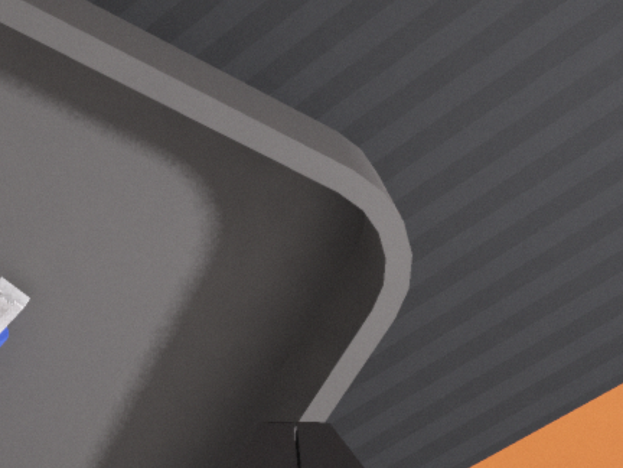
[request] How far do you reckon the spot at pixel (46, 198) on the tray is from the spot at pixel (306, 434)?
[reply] approx 11.4cm
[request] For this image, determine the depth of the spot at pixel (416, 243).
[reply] I'd say 21.4cm.
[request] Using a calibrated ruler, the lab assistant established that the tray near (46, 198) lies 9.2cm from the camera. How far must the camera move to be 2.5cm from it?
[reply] It works out to 6.7cm.
